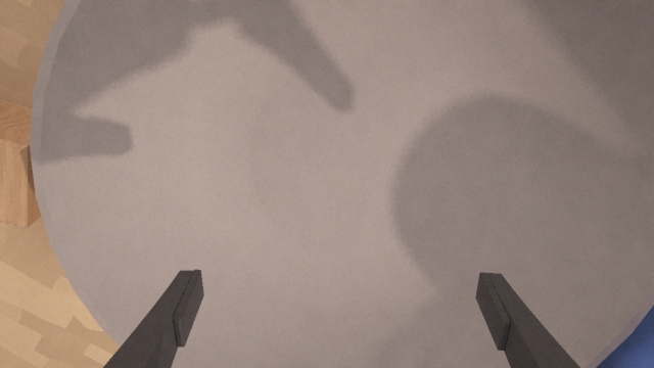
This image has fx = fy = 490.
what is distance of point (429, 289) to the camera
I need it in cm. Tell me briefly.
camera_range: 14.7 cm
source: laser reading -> Point (429, 289) is at a depth of 14.7 centimetres.
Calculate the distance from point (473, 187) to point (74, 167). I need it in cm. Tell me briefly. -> Measured point to point, point (473, 187) and point (74, 167) are 10.2 centimetres apart.
